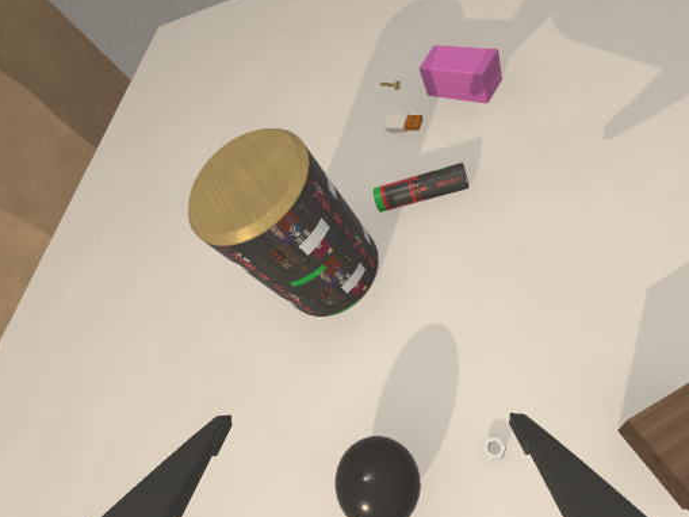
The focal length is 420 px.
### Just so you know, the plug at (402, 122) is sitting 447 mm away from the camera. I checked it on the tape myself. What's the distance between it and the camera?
According to the information above, 447 mm.

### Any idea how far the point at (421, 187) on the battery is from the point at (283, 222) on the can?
I get 161 mm.

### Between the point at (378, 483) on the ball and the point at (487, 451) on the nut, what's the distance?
80 mm

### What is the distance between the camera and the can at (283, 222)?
The depth is 272 mm.

